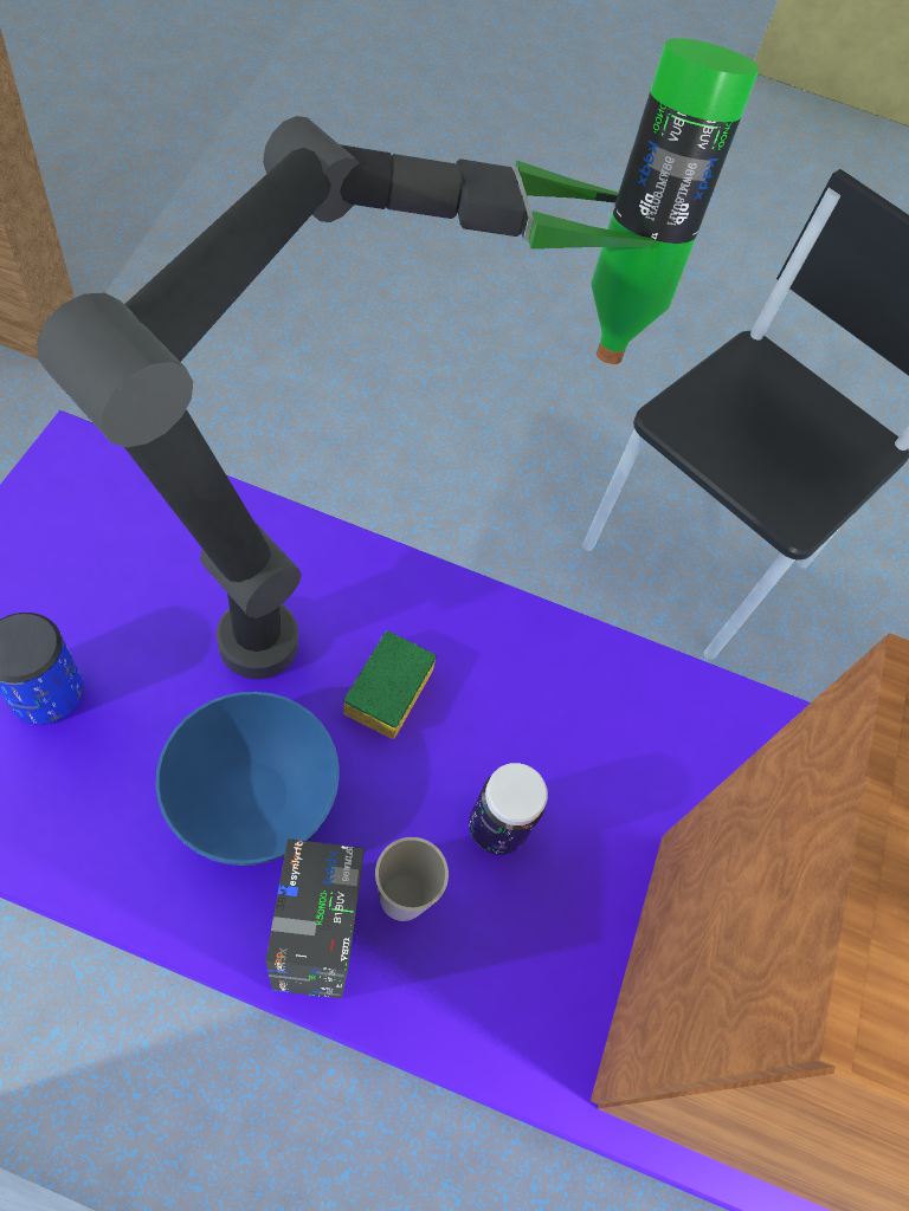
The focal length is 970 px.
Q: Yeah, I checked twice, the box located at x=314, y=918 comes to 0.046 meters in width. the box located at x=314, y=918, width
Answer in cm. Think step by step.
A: Physical span ≈ 4.6 cm (given)
No estimate is needed, so the answer is 4.6 cm.
